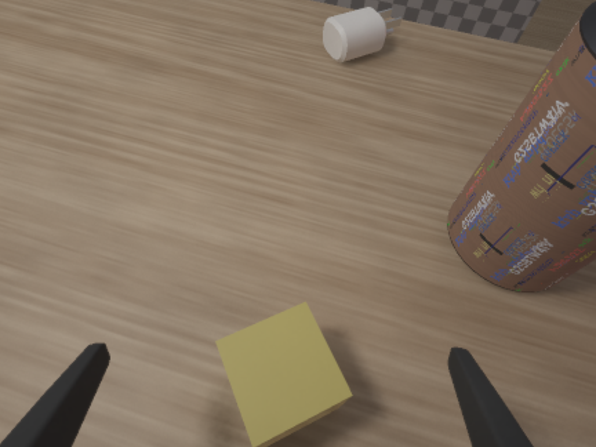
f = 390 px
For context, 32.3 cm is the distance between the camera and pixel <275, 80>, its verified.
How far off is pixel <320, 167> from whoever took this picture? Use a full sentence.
In camera coordinates, pixel <320, 167> has a depth of 27.7 cm.
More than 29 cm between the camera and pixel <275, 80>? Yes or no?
yes
